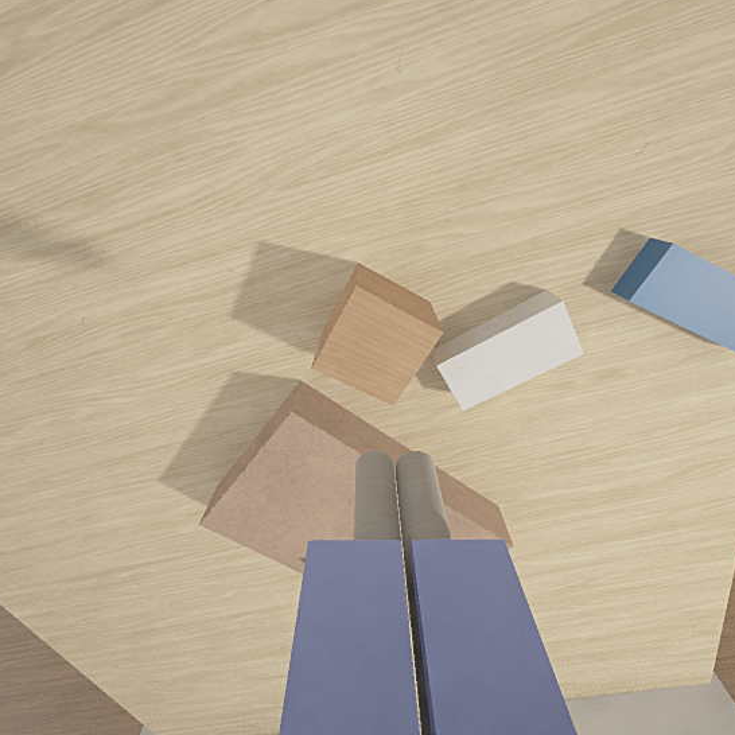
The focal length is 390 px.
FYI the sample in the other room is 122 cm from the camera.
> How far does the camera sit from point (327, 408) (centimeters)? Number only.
30.6
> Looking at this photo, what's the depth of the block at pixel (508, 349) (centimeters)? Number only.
27
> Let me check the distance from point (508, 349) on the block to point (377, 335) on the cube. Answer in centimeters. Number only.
10
